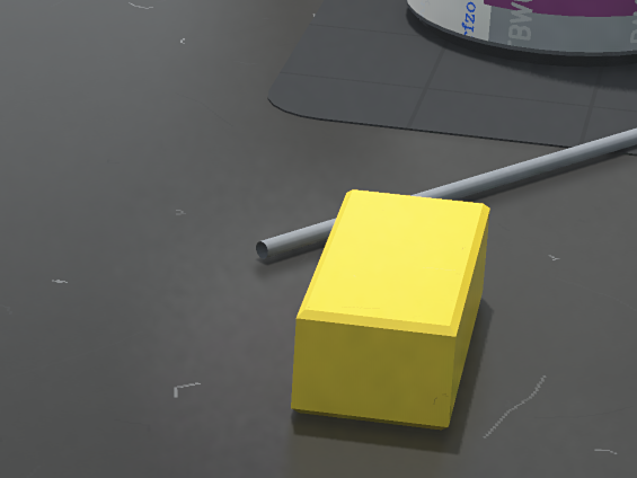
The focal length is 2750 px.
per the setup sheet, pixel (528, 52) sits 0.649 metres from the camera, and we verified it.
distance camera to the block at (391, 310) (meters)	0.467
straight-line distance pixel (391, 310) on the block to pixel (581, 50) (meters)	0.195
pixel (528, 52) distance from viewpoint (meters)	0.649
